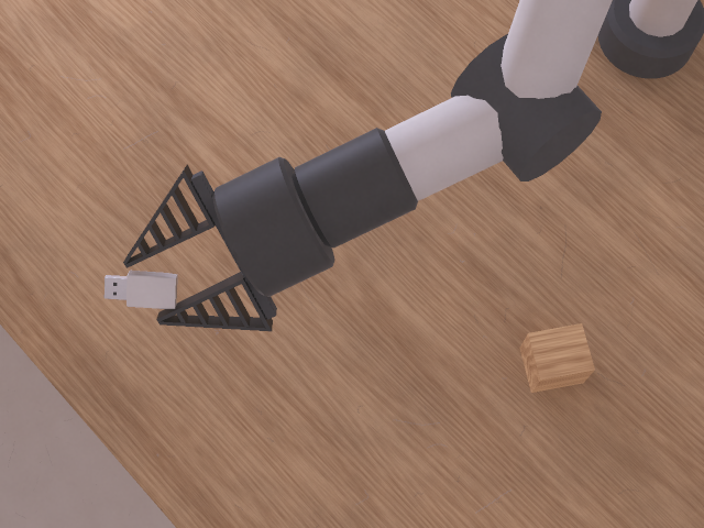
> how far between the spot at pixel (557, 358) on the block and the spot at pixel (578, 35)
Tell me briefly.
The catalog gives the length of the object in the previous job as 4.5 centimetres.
I get 22.2 centimetres.
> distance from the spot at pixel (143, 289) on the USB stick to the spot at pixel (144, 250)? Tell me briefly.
2.2 centimetres or so.
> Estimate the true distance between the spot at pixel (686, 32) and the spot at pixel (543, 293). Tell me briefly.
The distance is about 20.8 centimetres.
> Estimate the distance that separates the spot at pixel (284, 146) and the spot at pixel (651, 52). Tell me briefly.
~25.9 centimetres
